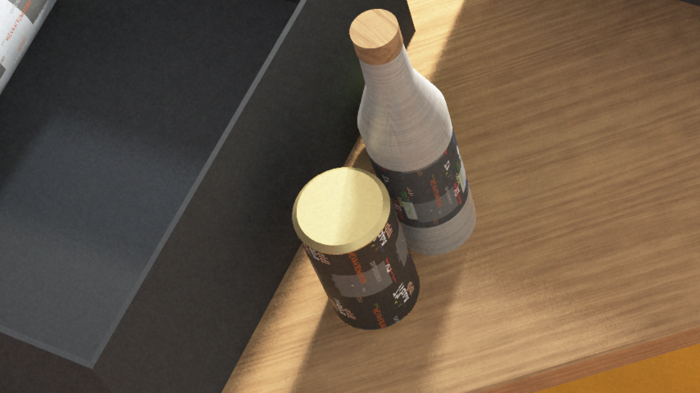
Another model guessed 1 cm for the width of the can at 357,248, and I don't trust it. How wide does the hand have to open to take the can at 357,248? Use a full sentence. The true width of the can at 357,248 is 6.4 cm.
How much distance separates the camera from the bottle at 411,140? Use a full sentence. The bottle at 411,140 sits 92.2 cm from the camera.
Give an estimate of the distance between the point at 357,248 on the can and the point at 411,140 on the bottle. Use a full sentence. The vector from the point at 357,248 on the can to the point at 411,140 on the bottle has a length of 7.8 cm.
